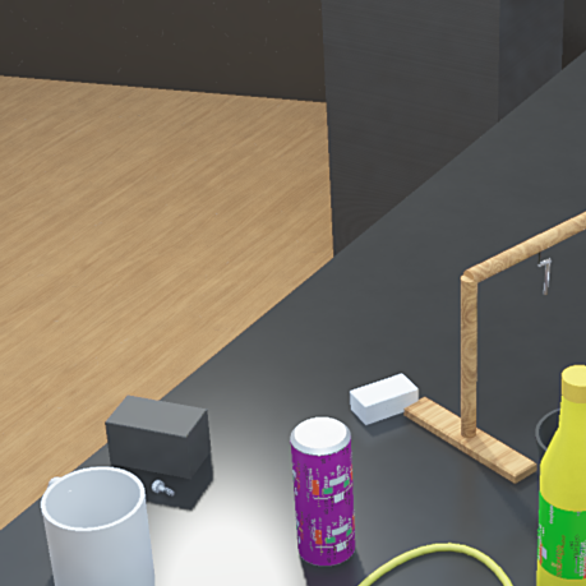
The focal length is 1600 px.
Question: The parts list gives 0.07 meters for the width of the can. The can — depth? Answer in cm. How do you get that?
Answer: Real span = 7.0 cm (from the question)
Edges: (294, 493), (353, 490)
Span in the image = sqrt((353 - 294)**2 + (493 - 490)**2) = 59 px
Depth = focal length * real span / span in the image = 1600 * 7.0 / 59 = 189.8 cm
